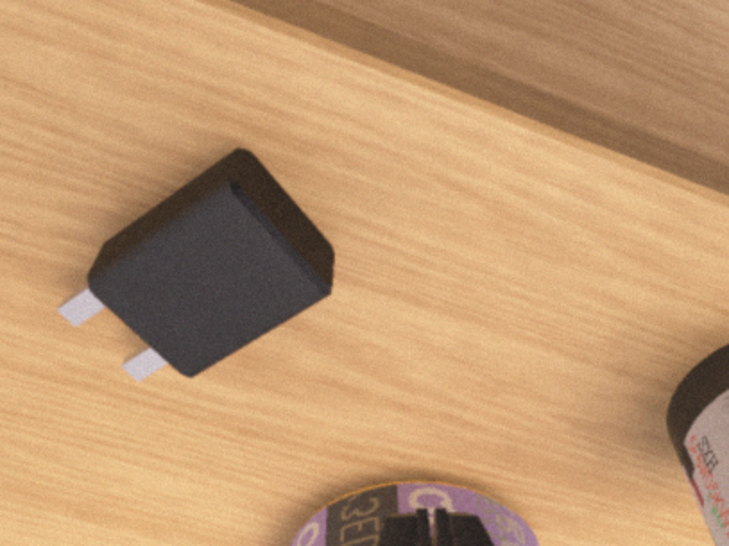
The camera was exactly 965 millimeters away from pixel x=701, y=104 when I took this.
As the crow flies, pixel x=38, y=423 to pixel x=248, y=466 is 71 millimeters.
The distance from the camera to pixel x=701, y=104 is 965 millimeters.
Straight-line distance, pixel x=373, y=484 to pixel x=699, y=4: 805 millimeters.
